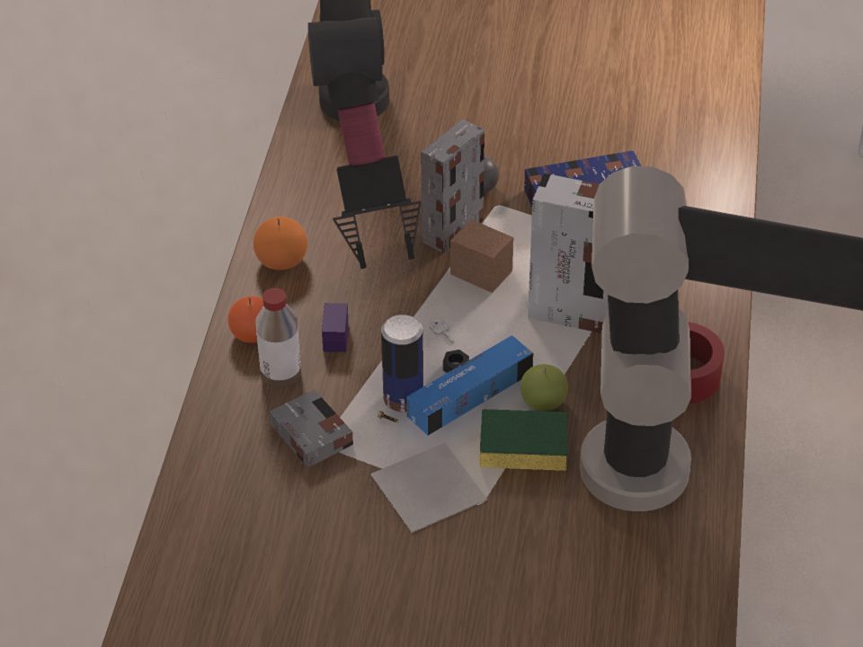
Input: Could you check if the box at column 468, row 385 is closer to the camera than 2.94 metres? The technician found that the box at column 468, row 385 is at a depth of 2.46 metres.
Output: Yes.
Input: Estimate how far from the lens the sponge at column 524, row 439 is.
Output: 2.4 metres.
